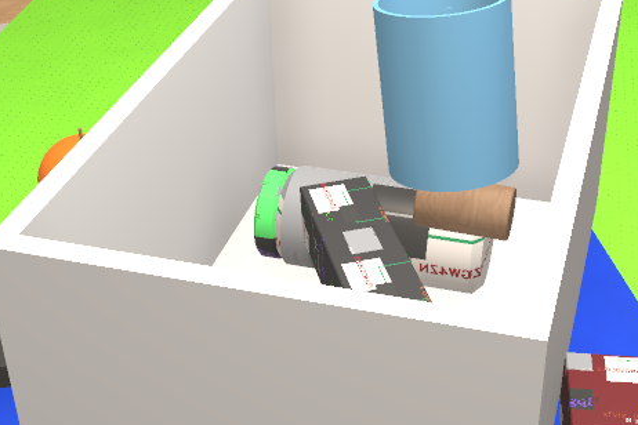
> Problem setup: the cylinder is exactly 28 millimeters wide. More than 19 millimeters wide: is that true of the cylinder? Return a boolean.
True
